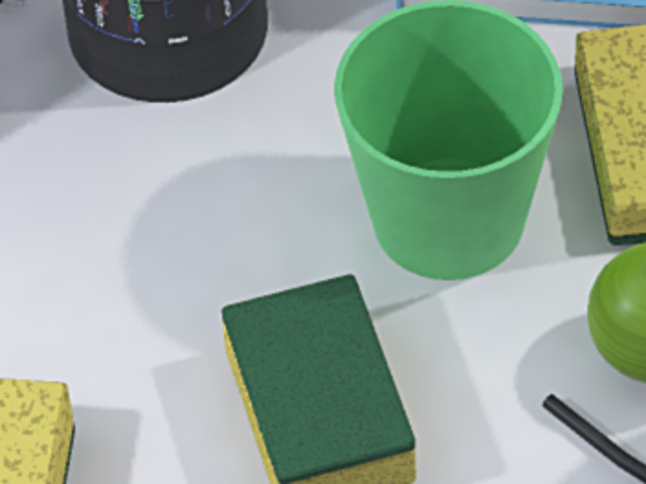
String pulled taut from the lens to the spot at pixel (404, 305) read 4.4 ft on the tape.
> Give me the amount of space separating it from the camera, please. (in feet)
4.4 ft, going by the figure you gave.
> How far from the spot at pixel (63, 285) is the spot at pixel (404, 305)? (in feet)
0.5 ft
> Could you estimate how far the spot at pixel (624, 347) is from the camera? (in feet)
Depth: 4.2 ft.
